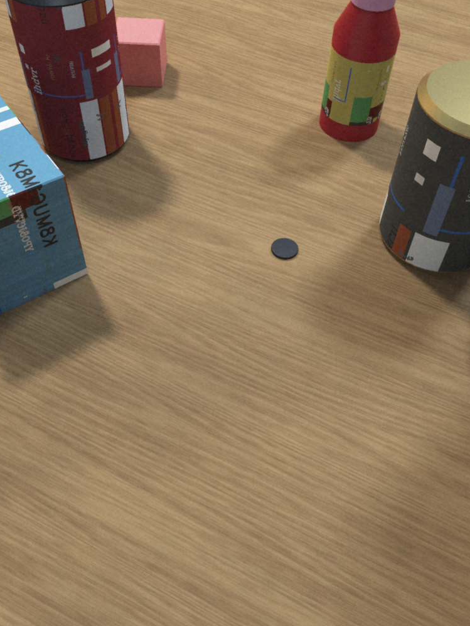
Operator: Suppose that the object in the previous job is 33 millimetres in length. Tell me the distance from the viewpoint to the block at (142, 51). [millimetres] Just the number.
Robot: 505
